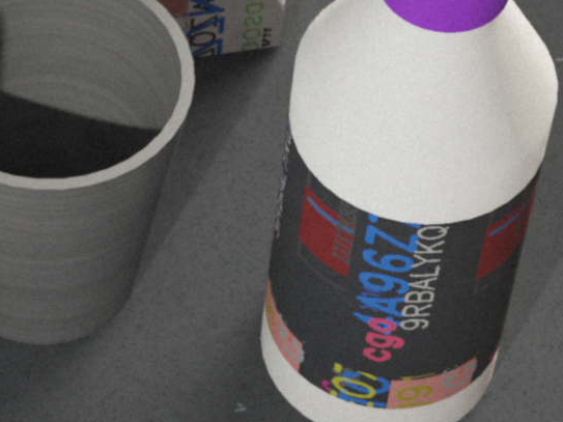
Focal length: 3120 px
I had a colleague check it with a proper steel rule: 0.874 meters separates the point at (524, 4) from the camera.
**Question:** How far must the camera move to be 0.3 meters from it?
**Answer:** It works out to 0.574 meters.

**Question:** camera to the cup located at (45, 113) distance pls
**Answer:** The depth is 0.798 meters.

